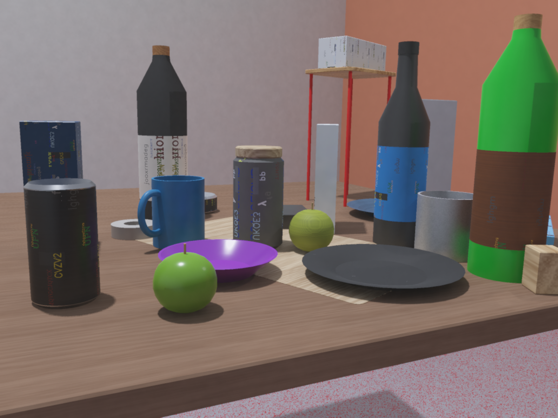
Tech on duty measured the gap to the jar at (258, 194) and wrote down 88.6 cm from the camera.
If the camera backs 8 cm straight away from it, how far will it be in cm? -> 96.6 cm.
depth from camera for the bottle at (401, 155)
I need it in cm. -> 92.3 cm.
